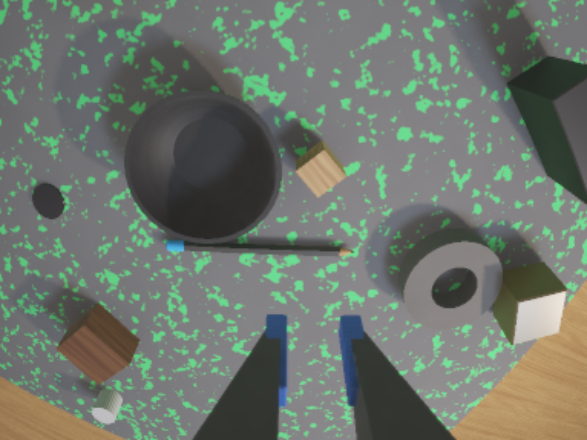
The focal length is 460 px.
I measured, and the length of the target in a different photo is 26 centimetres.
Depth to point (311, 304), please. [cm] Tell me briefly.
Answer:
Somewhere near 30.8 centimetres.
